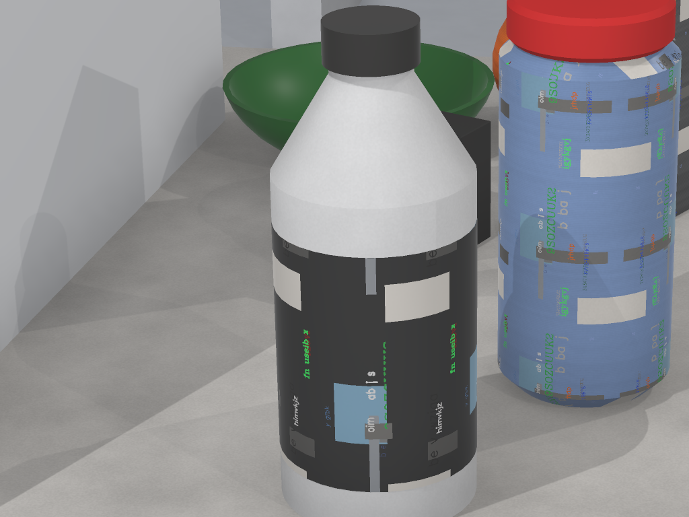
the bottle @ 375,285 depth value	26.4 inches.
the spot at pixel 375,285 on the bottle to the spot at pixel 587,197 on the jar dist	4.2 inches.
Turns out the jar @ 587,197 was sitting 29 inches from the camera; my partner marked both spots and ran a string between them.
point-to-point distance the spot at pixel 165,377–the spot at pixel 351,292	6.1 inches.
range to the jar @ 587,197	29 inches.
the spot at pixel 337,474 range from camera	27.3 inches.
